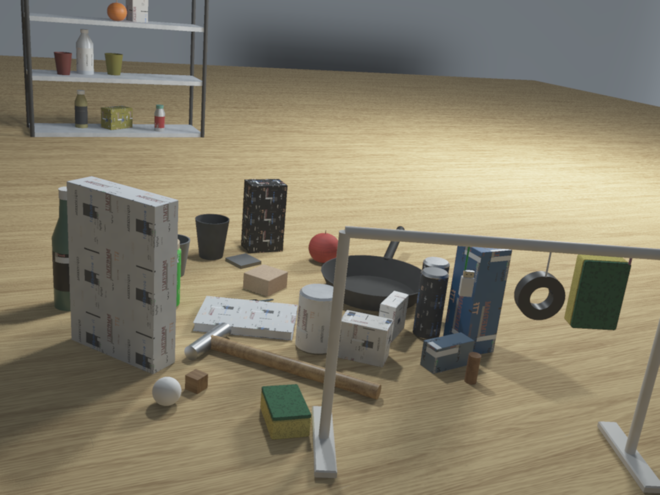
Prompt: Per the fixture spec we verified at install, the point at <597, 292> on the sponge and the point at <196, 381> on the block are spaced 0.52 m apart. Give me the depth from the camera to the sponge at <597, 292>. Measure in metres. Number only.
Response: 0.831

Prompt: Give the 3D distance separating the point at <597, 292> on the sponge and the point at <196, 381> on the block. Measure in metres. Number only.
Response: 0.52

